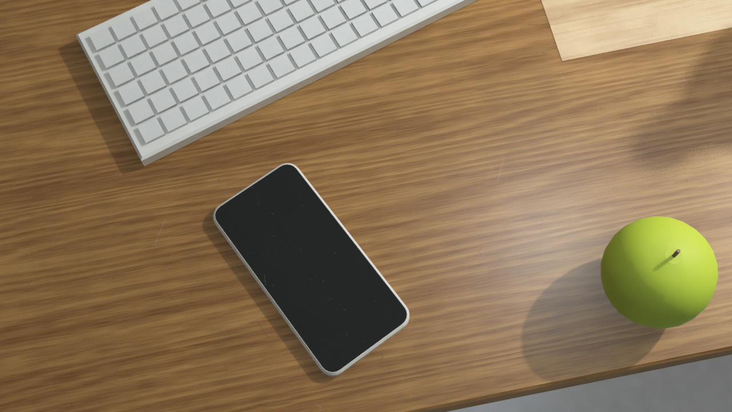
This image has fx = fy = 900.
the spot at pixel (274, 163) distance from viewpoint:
701mm.
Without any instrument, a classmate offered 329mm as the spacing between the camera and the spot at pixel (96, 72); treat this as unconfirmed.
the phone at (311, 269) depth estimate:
660mm.
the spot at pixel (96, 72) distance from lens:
718mm.
